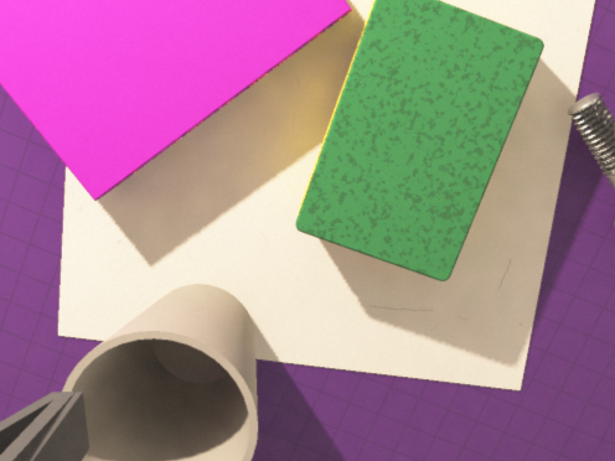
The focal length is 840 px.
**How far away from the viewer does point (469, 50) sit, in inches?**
13 inches

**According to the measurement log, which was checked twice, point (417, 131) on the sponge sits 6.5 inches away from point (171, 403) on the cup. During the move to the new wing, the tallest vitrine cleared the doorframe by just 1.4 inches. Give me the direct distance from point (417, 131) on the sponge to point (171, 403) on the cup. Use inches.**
6.5 inches

